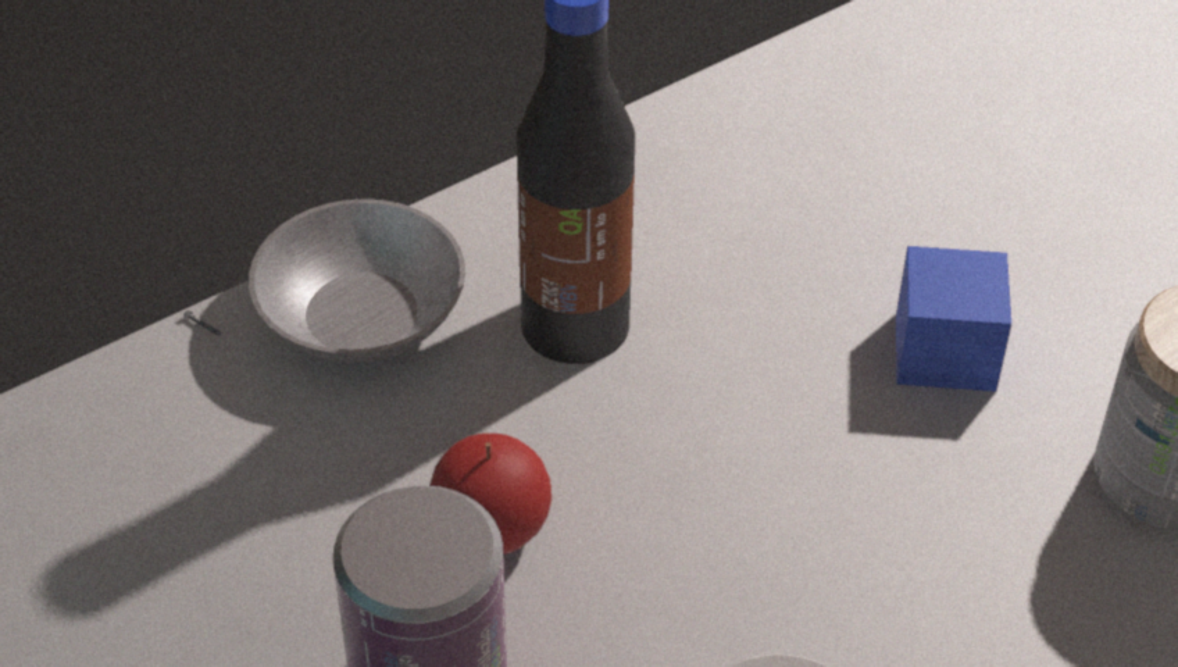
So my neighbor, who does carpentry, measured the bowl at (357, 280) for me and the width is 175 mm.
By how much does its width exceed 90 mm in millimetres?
85 mm.
